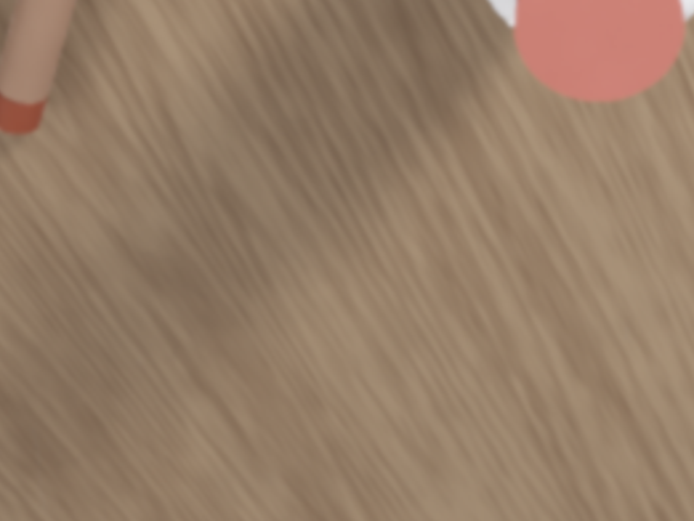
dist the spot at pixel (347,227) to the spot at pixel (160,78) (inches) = 3
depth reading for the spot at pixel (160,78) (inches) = 15
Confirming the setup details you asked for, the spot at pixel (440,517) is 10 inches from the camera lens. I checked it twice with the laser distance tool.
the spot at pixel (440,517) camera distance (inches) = 10
